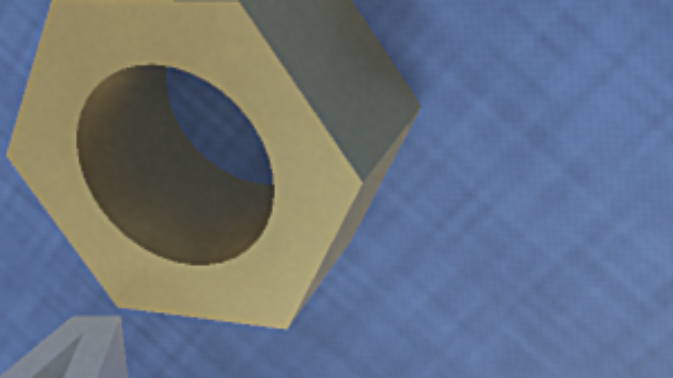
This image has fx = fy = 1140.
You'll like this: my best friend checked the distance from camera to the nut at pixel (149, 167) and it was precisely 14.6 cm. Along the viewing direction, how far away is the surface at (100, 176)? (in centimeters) 13.8 cm.
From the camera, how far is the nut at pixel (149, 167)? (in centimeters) 14.6 cm.
